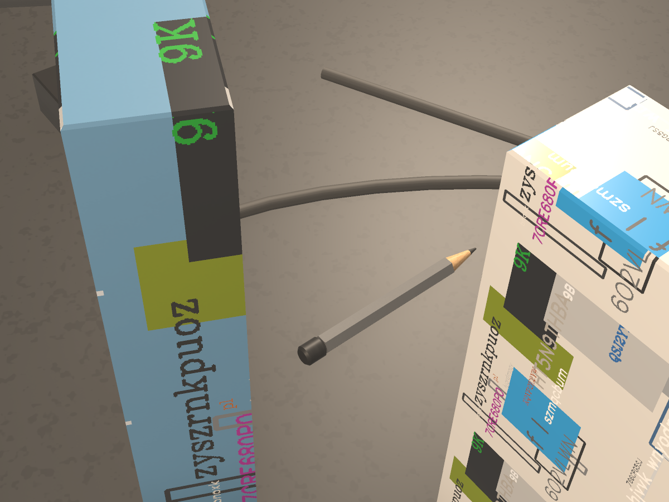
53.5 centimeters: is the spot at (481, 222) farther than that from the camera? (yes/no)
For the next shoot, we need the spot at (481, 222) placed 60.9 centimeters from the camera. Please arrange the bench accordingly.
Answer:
no
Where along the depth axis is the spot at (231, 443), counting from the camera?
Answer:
roughly 30.8 centimeters
